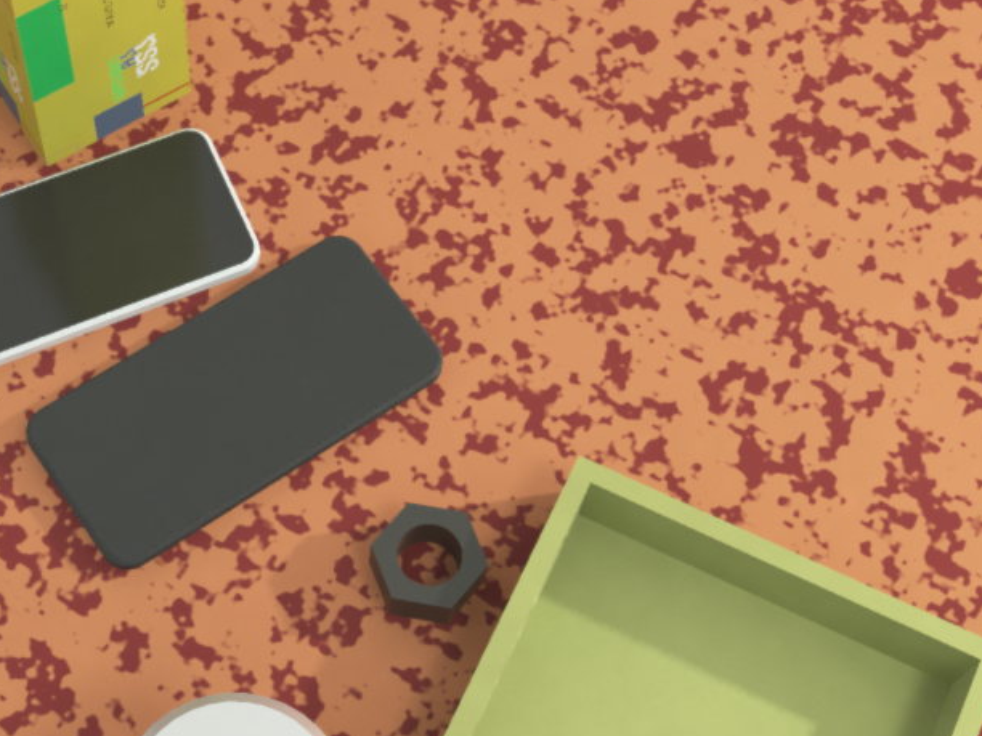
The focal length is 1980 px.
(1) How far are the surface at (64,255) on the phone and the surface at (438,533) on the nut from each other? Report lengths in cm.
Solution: 19.1 centimetres
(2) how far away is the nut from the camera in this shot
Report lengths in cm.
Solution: 74.8 centimetres
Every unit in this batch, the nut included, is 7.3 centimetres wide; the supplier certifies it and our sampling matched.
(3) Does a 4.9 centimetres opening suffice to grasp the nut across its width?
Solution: No
